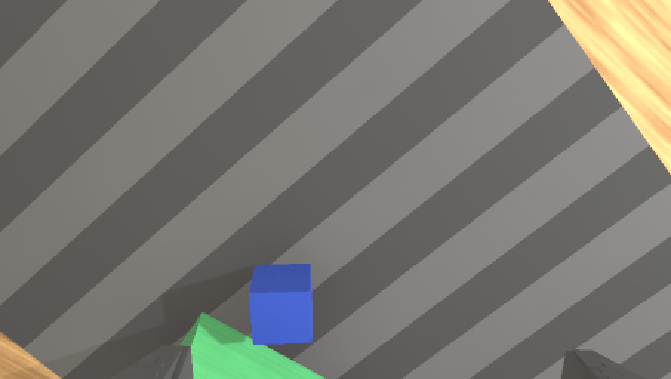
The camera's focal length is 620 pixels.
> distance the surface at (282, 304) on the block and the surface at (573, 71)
The direct distance between the surface at (282, 304) on the block and the surface at (573, 71) works out to 15.7 cm.
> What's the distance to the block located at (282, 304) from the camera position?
Measured from the camera, the block located at (282, 304) is 26.3 cm away.
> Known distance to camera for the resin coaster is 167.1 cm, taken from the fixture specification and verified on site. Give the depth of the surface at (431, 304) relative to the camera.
Along the camera's viewing axis, the surface at (431, 304) is 29.4 cm out.
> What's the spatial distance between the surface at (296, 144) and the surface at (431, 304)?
As the crow flies, the surface at (296, 144) to the surface at (431, 304) is 10.1 cm.
